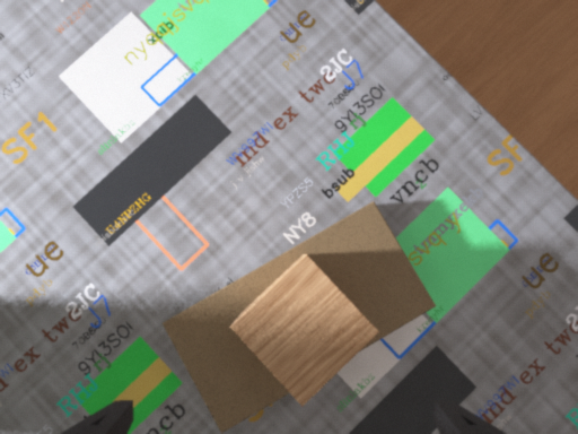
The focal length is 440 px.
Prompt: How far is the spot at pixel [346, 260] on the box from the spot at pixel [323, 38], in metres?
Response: About 0.149 meters

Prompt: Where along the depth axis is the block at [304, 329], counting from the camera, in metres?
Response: About 0.207 meters

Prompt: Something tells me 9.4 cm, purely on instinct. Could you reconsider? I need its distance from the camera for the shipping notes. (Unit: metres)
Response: About 0.207 meters

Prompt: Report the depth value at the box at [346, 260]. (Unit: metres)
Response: About 0.259 meters

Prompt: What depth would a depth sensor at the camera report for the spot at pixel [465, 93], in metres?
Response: About 0.293 meters

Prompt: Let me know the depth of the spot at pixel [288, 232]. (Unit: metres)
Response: About 0.285 meters

